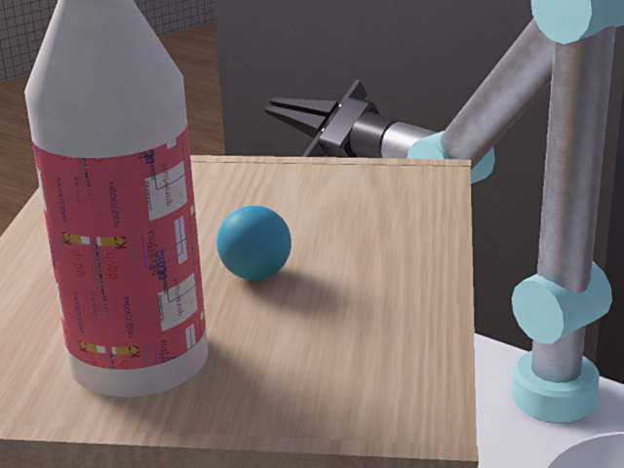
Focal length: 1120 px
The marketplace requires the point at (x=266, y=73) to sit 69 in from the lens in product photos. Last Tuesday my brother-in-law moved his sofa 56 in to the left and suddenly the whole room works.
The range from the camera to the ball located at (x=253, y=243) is 23 in.
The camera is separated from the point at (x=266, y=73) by 77 in.
